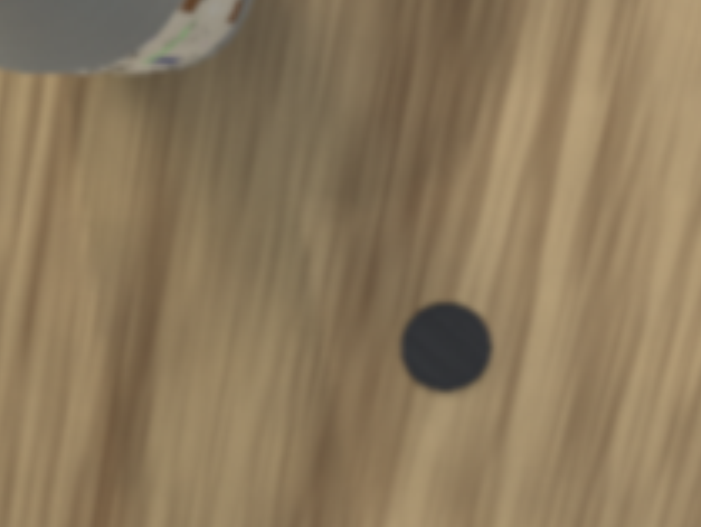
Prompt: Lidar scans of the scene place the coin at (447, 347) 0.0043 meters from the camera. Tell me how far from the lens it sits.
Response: 0.0043 meters can't be right. It looks like about 0.308 meters.

